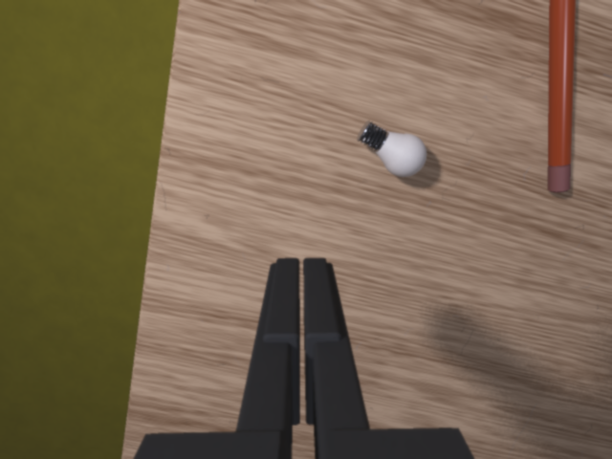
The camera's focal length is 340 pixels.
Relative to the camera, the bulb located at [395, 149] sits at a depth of 16.8 cm.
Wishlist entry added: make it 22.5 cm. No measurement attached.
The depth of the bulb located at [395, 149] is 16.8 cm.
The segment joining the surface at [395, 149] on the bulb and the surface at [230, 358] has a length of 16.5 cm.
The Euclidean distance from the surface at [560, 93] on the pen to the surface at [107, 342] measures 128.9 cm.
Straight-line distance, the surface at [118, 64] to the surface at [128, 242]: 47.9 cm.
